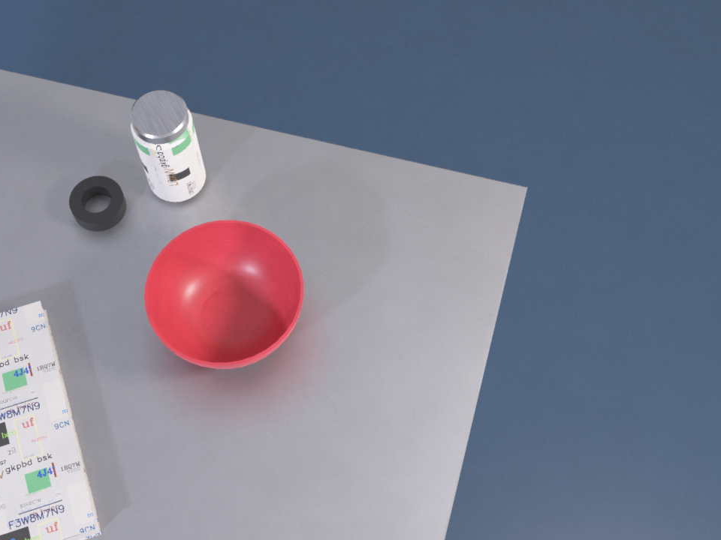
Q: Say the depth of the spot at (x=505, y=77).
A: 239.8 cm
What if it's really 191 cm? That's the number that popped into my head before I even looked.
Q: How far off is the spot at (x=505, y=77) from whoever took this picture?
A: 239.8 cm
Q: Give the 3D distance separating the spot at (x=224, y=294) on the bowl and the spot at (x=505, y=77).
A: 131.9 cm
